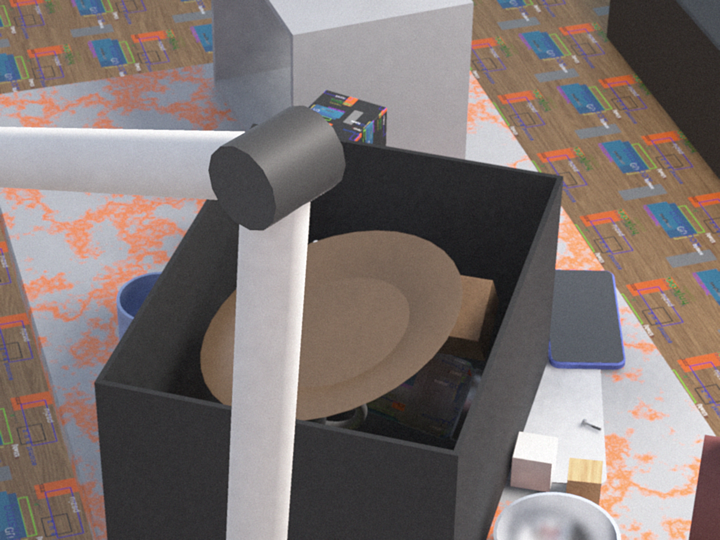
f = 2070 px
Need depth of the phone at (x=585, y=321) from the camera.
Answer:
2.07 metres
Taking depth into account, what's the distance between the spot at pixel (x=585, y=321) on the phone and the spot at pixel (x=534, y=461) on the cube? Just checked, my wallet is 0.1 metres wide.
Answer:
0.25 metres
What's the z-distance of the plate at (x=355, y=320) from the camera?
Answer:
1.79 metres
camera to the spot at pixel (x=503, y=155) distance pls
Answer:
2.33 metres
